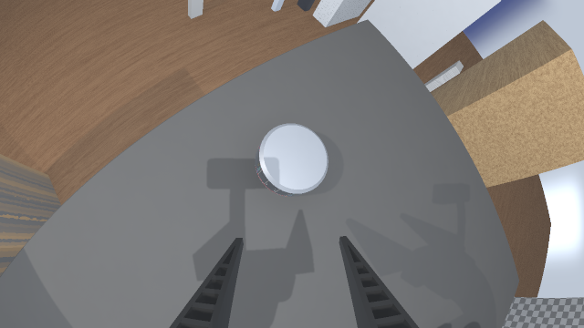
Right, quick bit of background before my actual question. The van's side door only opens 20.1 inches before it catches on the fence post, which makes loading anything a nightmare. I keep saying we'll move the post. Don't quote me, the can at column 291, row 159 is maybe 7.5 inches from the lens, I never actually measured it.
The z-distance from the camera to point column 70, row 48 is 37.8 inches.
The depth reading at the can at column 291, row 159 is 10.5 inches.
